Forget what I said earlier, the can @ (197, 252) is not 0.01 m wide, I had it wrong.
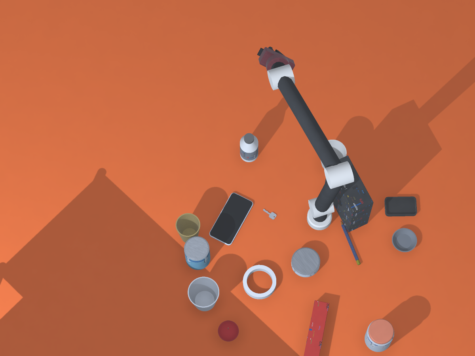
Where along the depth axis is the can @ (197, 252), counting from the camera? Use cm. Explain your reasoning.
Physical size ≈ 7.1 cm
Edges: (185, 254), (209, 251)
Apparent size = sqrt((209 - 185)^2 + (254 - 251)^2) = 24 px
Focal length ≈ 1270 px
Depth = focal length * physical size / apparent size = 1270 * 7.1 / 24 = 375.7 cm
